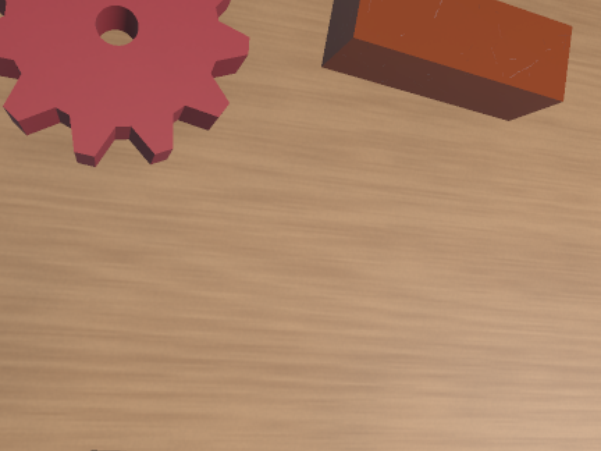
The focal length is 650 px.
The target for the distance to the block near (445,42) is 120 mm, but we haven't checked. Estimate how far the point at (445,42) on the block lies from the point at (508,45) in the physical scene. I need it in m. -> 0.016 m
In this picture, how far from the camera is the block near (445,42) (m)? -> 0.137 m
